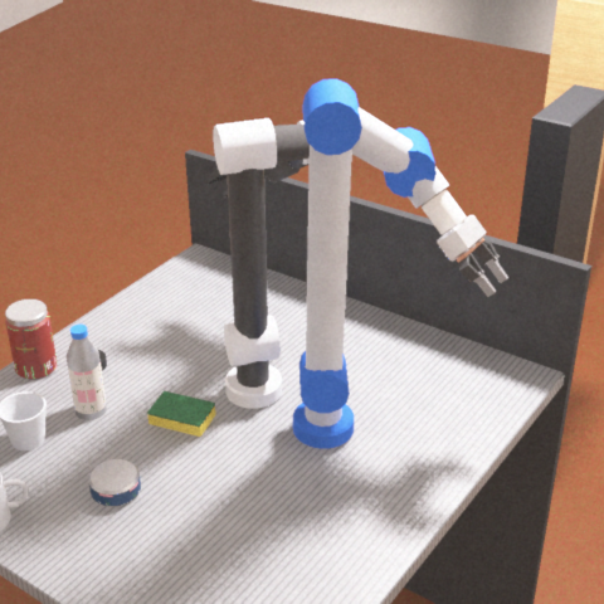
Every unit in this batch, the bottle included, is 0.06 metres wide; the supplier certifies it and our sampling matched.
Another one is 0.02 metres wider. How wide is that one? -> 0.08 metres
